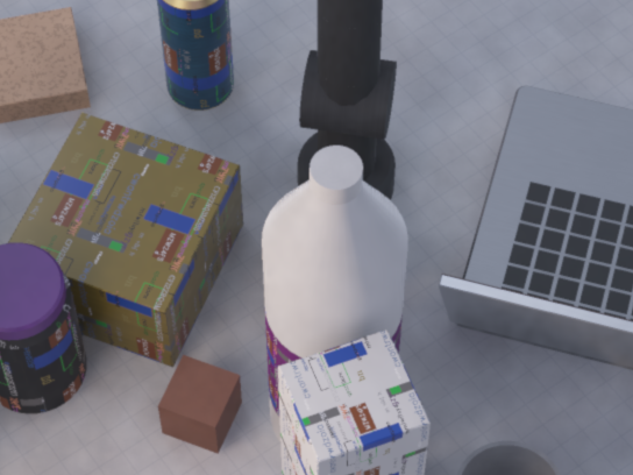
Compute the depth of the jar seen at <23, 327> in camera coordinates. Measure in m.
about 1.2 metres
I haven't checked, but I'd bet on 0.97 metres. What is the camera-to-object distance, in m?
about 1.2 metres
